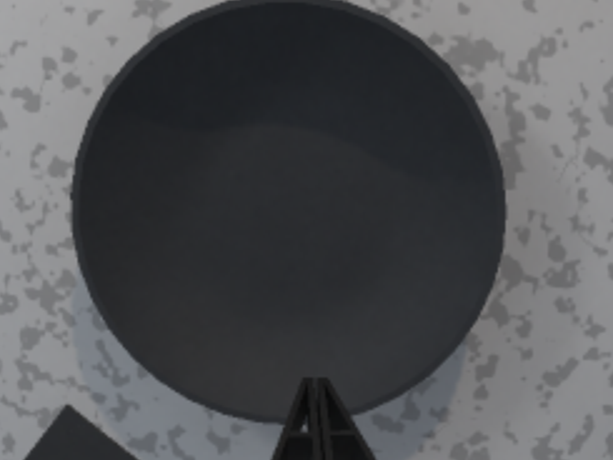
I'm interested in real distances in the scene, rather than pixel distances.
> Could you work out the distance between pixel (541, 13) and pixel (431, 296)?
About 4.3 in
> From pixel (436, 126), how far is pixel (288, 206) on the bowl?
About 2.3 in
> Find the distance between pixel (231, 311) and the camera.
About 9.5 in
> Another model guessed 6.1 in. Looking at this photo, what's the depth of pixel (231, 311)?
About 9.5 in
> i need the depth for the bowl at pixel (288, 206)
About 9.2 in
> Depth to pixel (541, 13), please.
About 8.7 in
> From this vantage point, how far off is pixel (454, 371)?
About 9.7 in
